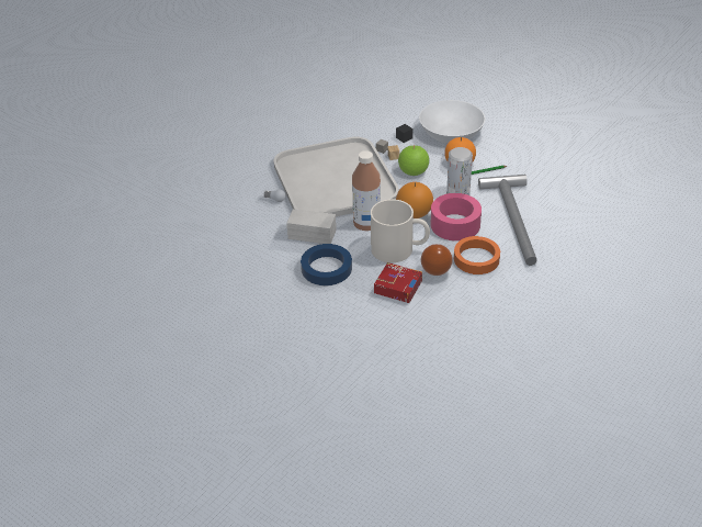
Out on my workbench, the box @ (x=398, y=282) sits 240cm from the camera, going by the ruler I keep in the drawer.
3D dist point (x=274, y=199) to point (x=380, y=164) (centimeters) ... 34
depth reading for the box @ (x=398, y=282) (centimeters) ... 240
